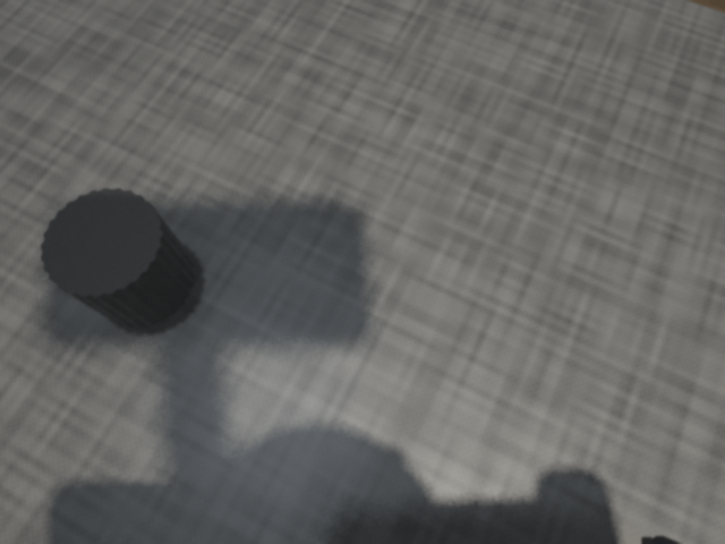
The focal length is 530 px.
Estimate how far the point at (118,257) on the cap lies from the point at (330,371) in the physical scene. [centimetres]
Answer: 6.4
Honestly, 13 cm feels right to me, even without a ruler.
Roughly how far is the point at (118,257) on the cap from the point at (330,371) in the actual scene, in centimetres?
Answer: 6.4
